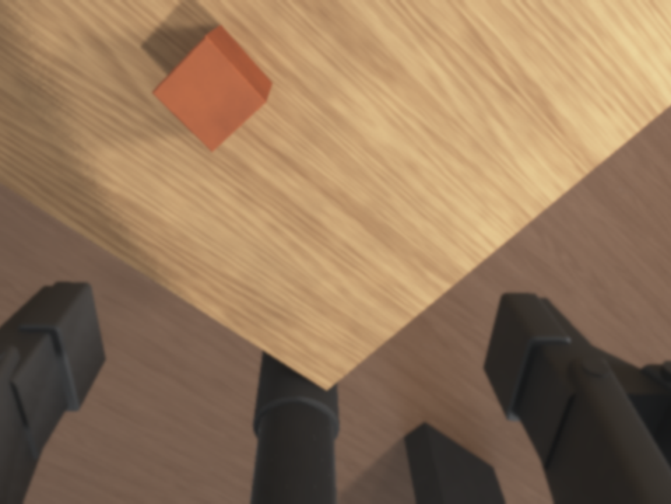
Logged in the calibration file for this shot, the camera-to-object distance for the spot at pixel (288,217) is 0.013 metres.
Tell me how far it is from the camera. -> It looks closer to 0.417 metres, so I'd double-check that 0.013 metres.
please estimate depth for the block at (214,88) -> 0.307 metres
